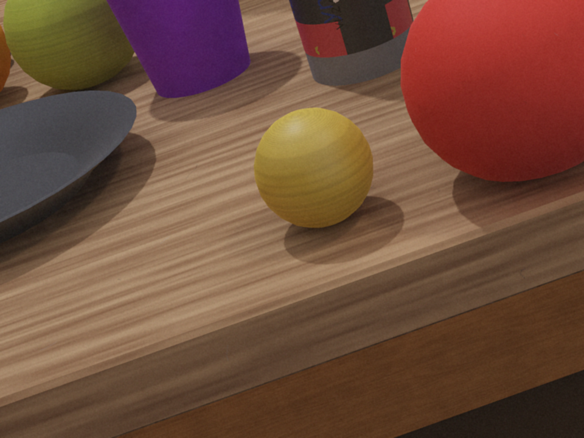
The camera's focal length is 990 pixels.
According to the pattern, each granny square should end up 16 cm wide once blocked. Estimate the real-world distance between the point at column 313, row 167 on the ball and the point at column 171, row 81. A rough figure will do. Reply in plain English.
Around 22 cm.
